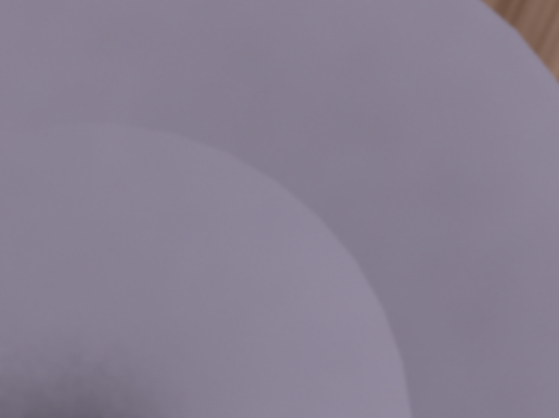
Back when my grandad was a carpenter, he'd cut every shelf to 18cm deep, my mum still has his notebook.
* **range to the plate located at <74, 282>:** 19.3cm.
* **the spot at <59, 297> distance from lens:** 19.3cm.
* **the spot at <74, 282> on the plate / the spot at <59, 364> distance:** 1.7cm.
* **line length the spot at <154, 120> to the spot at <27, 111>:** 2.5cm.
